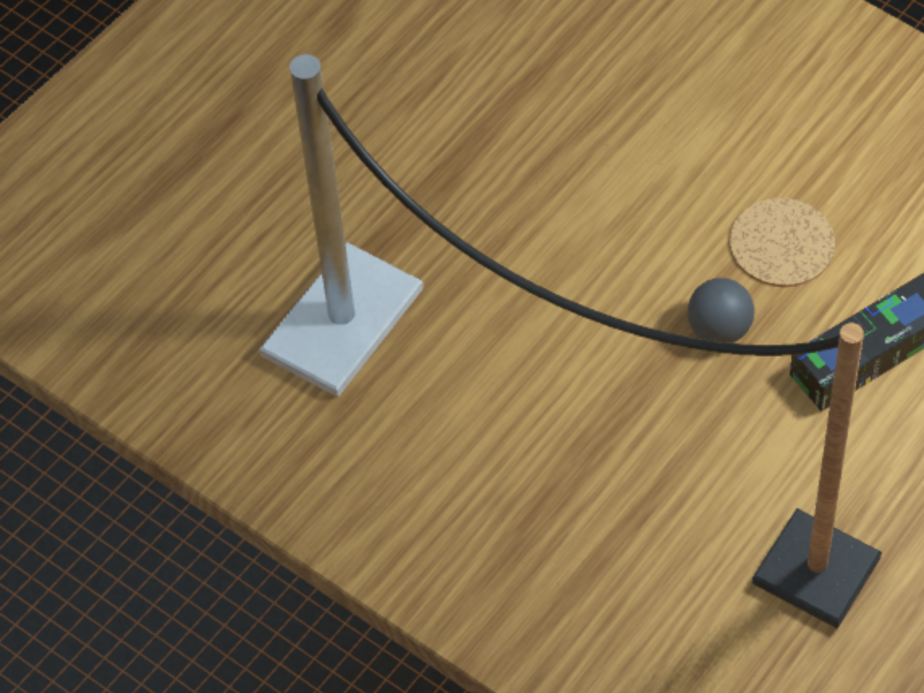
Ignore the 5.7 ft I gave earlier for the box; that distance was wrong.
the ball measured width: 0.2 ft.
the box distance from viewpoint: 7.2 ft.
